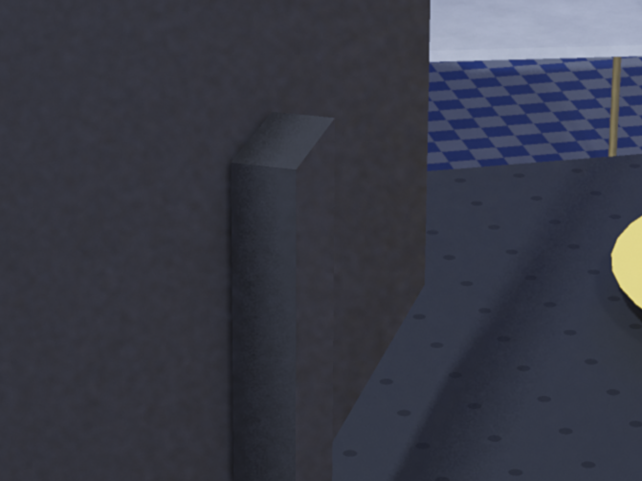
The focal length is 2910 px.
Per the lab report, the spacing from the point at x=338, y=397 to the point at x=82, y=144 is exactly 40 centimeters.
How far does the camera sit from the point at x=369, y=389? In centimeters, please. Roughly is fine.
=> 154 centimeters
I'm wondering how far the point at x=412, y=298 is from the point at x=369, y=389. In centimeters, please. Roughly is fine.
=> 12 centimeters
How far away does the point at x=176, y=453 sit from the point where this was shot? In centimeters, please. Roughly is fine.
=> 106 centimeters
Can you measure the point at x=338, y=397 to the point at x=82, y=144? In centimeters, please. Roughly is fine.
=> 40 centimeters
